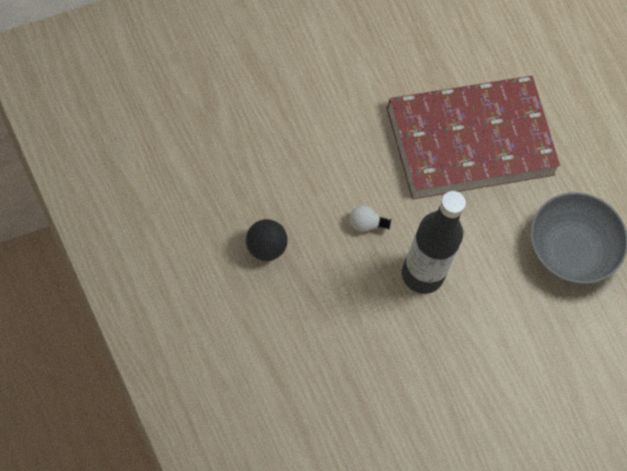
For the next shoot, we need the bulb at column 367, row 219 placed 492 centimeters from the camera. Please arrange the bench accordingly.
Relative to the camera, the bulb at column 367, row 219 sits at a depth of 355 centimeters.
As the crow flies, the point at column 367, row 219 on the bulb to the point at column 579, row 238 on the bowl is 30 centimeters.
